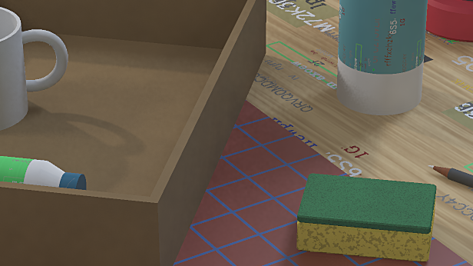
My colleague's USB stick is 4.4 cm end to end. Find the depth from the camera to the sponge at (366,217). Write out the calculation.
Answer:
Physical size: about 9.9 cm
Edges: (299, 211), (433, 223)
Apparent size = sqrt((433 - 299)^2 + (223 - 211)^2) = 135 px
Focal length: about 1510 px
Depth = focal length * physical size / apparent size = 1510 * 9.9 / 135 = 110.7 cm
